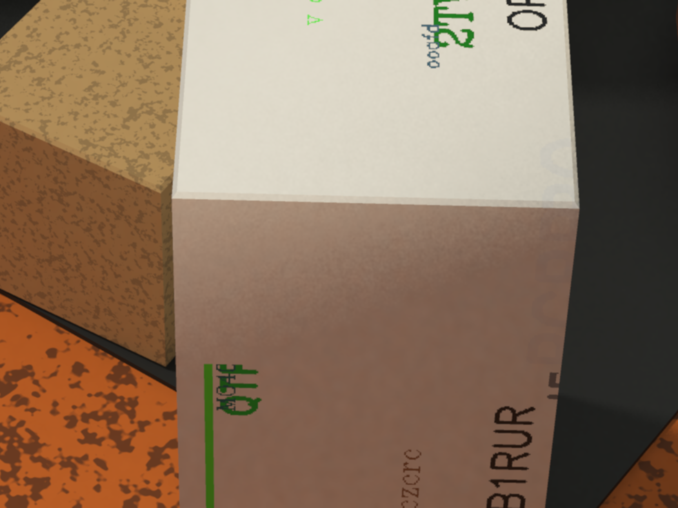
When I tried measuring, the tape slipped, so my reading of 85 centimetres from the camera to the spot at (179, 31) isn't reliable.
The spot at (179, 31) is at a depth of 61 centimetres.
